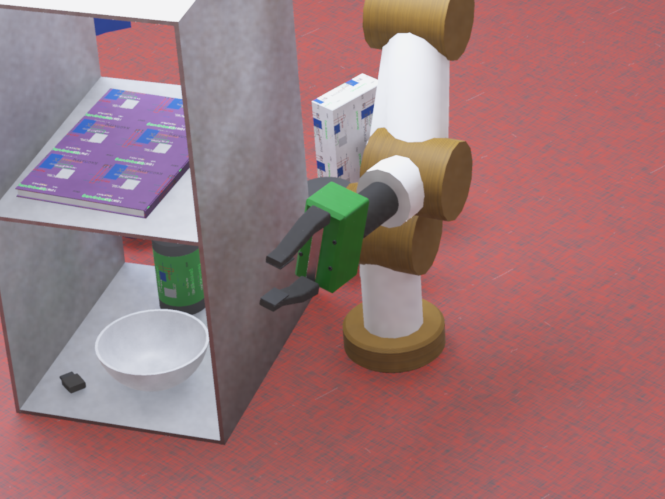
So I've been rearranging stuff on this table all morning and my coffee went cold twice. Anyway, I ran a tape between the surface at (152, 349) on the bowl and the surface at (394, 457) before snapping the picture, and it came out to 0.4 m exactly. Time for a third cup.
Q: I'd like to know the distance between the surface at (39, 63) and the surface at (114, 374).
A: 0.41 m
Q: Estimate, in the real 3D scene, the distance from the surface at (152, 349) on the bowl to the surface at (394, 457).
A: 0.4 m
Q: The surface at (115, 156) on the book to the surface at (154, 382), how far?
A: 0.3 m
